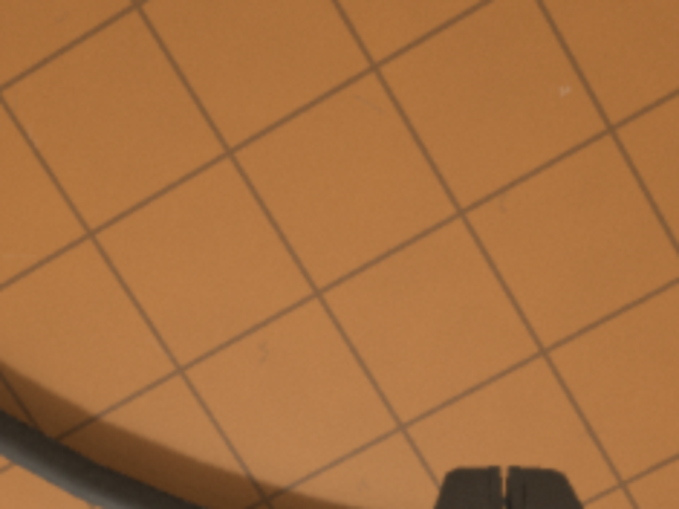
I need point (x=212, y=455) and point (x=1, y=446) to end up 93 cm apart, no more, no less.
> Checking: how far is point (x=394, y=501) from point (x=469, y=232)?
4.8 cm
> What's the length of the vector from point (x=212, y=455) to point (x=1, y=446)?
3.4 cm
